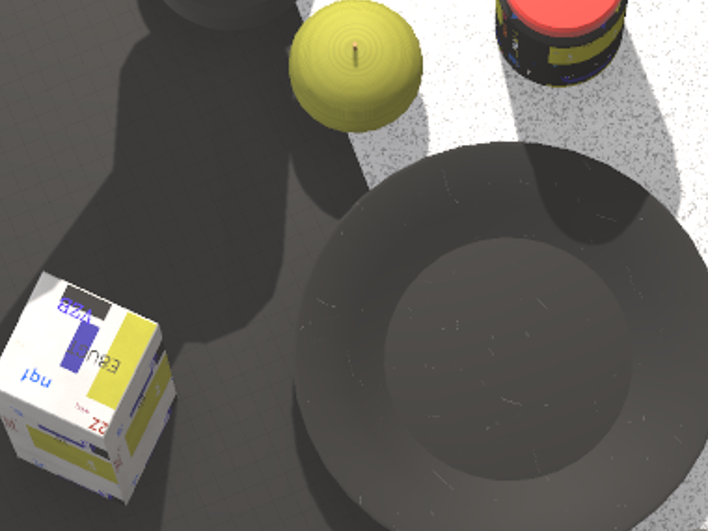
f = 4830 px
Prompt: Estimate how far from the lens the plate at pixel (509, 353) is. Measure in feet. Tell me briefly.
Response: In camera coordinates, the plate at pixel (509, 353) has a depth of 9.4 feet.

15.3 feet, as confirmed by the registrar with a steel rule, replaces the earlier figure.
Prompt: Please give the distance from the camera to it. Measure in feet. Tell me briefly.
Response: The plate at pixel (509, 353) has a depth from the camera of 15.3 feet.

